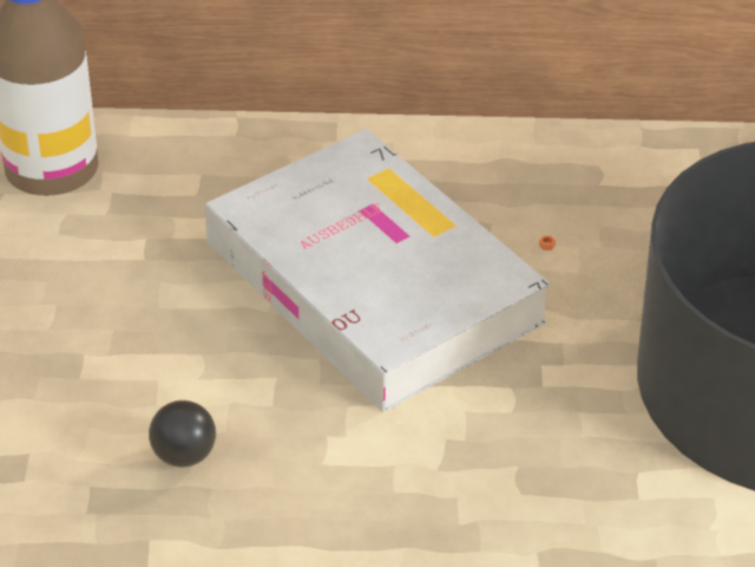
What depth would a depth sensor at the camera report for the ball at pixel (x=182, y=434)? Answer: 44.6in.
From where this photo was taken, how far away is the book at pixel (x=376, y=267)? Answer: 48.9in.
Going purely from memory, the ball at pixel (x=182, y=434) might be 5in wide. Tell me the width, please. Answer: 1.5in.
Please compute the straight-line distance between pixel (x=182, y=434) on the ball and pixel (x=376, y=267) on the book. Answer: 7.2in.
